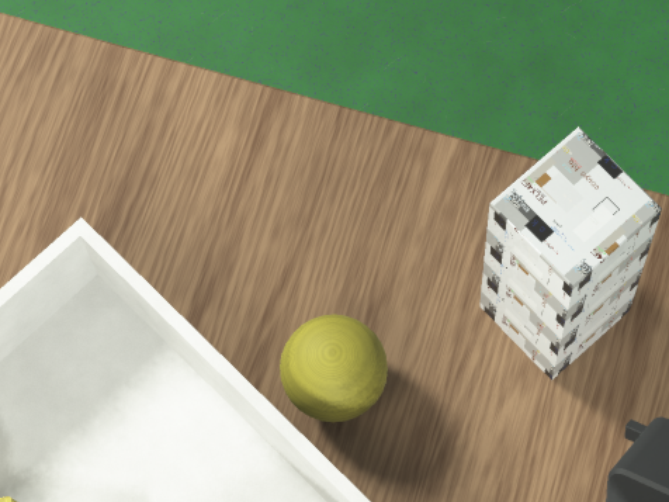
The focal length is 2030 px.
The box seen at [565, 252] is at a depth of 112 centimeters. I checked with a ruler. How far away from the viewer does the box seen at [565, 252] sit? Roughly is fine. 112 centimeters
